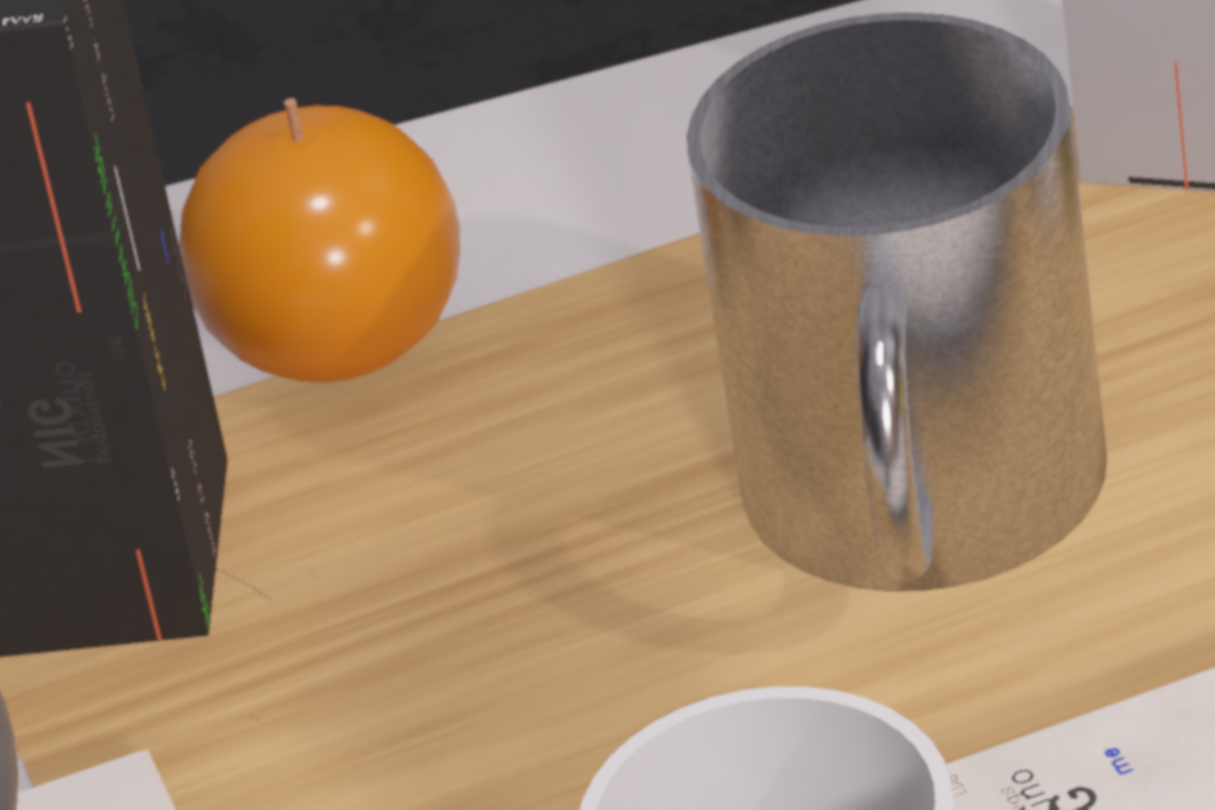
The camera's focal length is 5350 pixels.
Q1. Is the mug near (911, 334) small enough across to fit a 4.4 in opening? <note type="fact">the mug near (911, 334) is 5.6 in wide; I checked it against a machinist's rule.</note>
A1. No

